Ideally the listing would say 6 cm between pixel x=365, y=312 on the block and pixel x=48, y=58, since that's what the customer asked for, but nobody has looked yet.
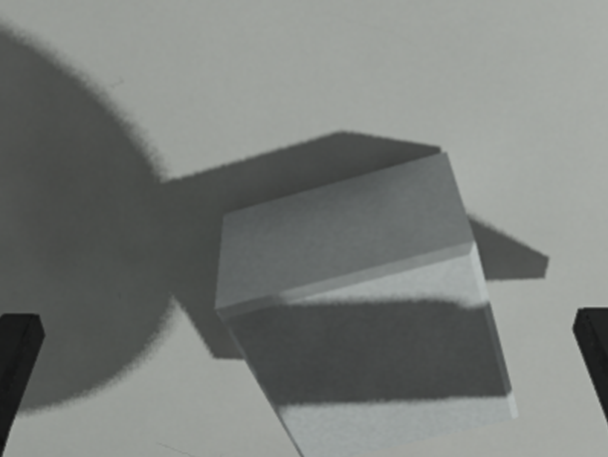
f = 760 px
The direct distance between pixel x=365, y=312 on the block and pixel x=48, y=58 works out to 5 cm.
